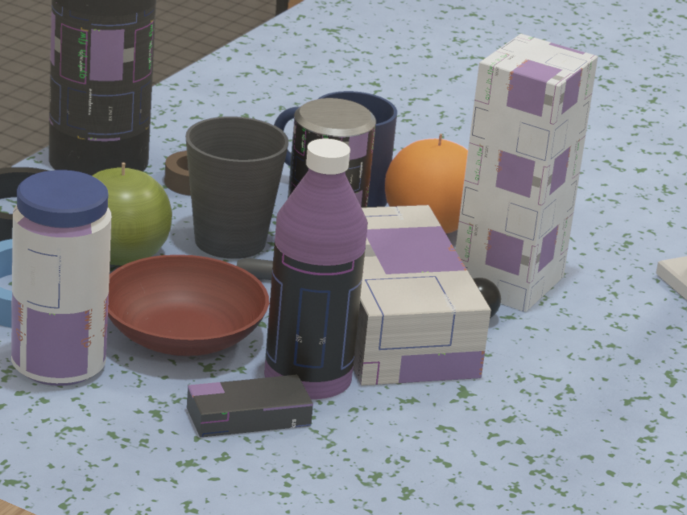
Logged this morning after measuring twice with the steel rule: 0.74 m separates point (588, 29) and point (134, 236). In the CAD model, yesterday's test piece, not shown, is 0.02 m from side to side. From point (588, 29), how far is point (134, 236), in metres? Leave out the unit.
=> 0.74
